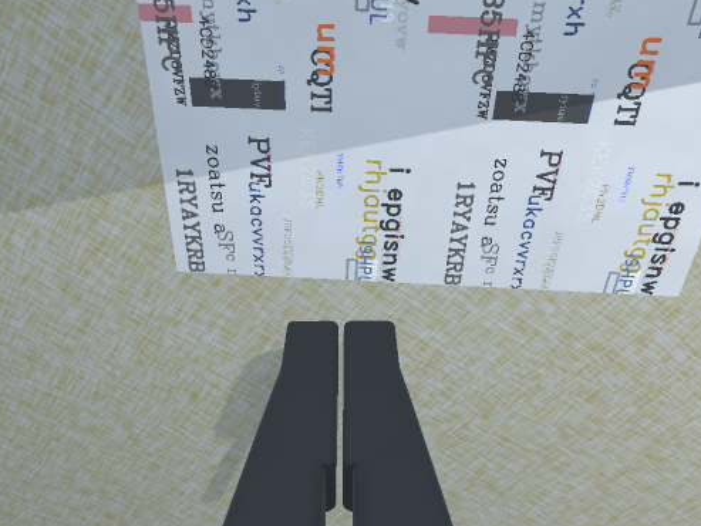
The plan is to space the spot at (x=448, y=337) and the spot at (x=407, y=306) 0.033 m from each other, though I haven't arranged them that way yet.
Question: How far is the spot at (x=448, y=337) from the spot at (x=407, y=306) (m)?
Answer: roughly 0.036 m

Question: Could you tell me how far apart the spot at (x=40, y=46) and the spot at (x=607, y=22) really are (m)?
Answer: roughly 0.269 m

